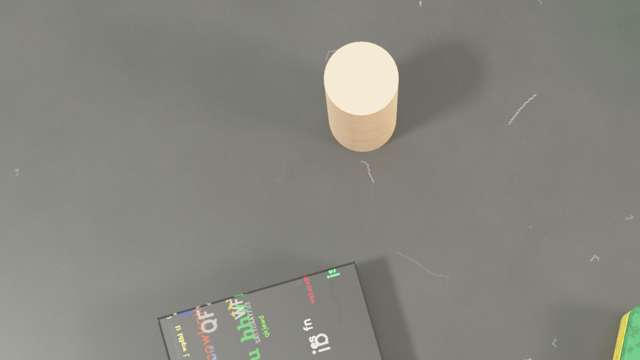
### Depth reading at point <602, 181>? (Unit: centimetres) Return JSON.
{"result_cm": 80.3}

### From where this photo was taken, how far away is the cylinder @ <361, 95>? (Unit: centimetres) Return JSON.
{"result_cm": 72.8}

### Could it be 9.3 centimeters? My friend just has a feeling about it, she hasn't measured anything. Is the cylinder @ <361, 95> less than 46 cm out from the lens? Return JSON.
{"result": false}

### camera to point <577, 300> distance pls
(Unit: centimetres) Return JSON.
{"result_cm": 79.8}

